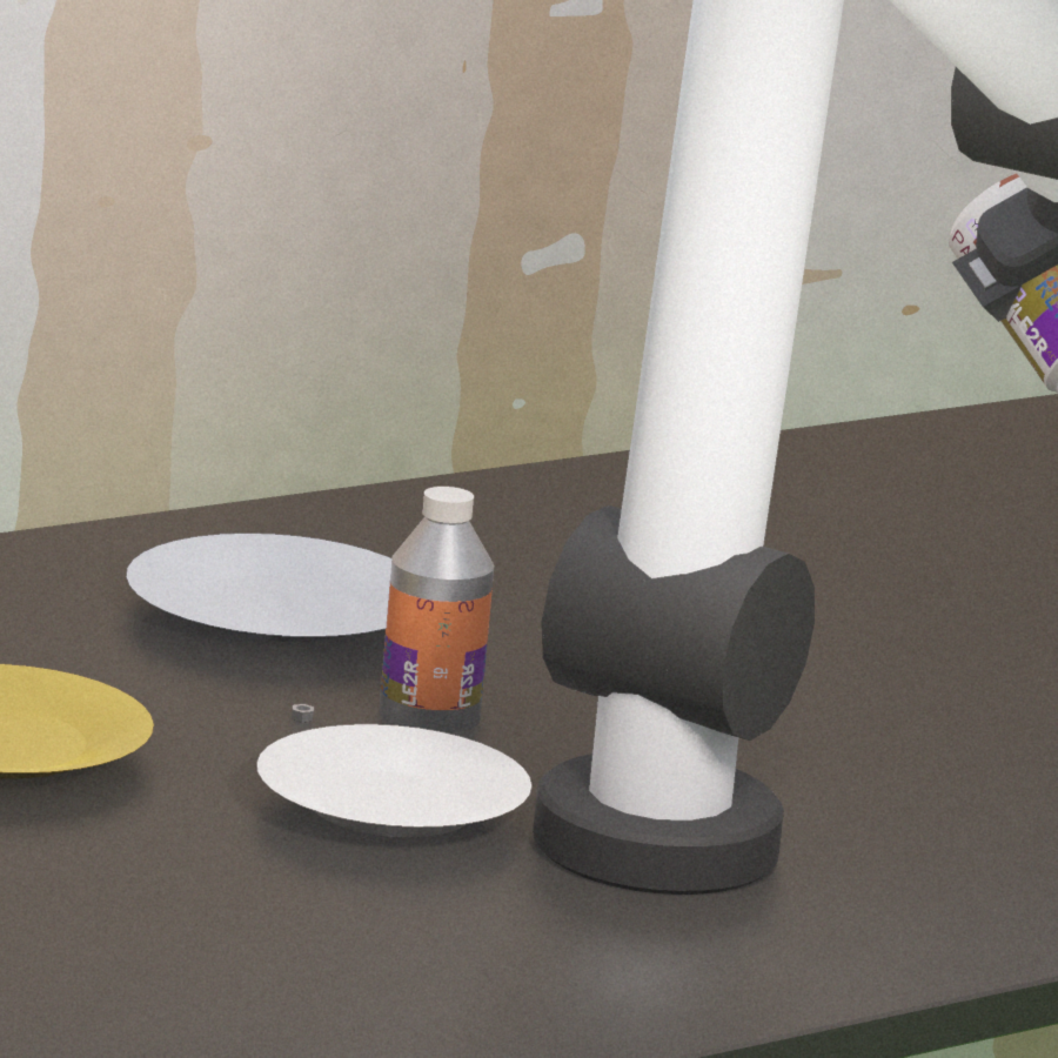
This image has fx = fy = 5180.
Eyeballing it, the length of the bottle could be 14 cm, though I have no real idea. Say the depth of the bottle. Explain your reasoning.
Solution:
Actual span ≈ 14.9 cm
Edge pixels: (427, 729), (450, 486)
Span in the image = √((450 - 427)² + (729 - 486)²) = 244 px
Depth = focal length · actual span / span in the image = 5180 · 14.9 / 244 = 316.3 cm
